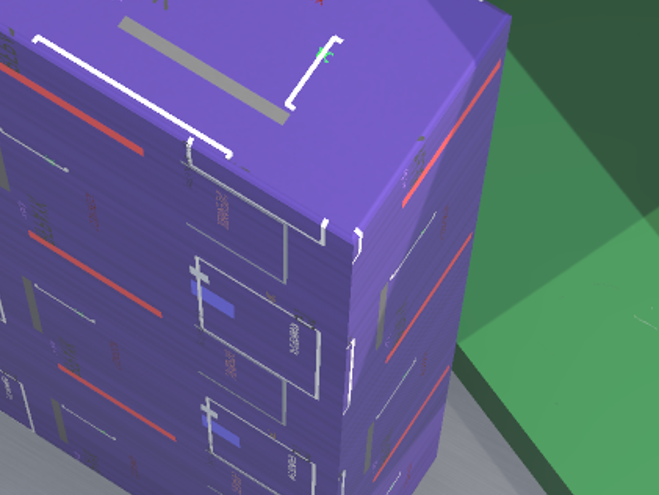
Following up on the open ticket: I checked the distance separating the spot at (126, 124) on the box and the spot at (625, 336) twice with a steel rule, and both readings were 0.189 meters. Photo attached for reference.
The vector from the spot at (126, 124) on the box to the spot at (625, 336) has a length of 0.189 meters.
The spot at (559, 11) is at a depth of 0.548 meters.
